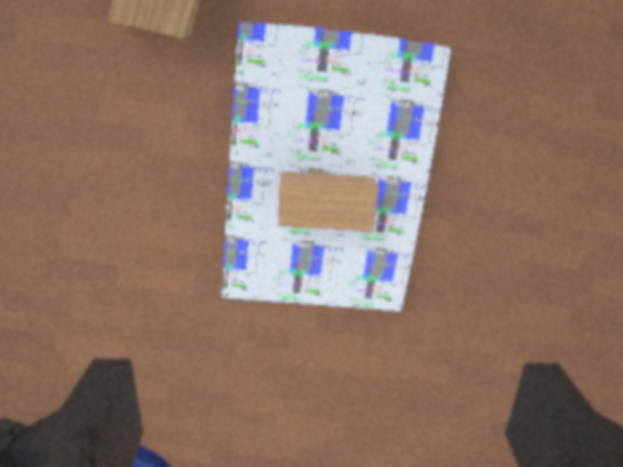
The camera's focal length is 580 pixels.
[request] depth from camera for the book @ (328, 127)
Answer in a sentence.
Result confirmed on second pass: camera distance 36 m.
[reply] Roughly 36 centimetres. The 36 m figure must have the wrong number or unit.
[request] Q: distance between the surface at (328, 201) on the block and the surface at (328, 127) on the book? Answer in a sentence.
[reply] My estimate is 4.7 centimetres.
